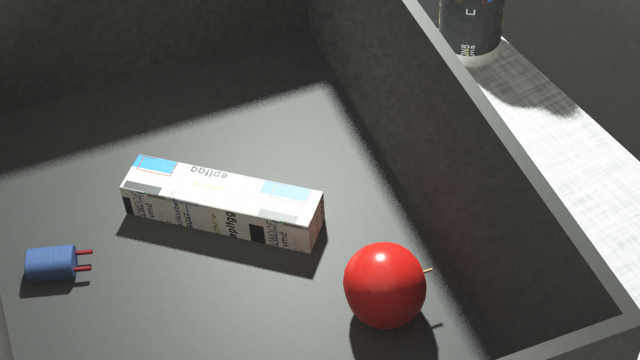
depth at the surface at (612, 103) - 121.6 centimeters
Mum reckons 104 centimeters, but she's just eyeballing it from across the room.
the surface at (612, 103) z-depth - 121.6 centimeters
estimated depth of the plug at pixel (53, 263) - 92.6 centimeters
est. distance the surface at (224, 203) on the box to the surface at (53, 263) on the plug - 15.9 centimeters
